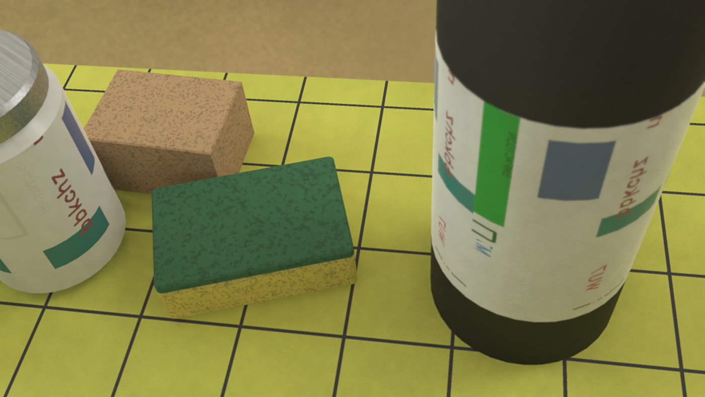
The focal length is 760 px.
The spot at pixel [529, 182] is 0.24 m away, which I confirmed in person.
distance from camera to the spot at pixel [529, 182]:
0.24 m
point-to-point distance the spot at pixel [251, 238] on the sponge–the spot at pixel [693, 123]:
0.25 m
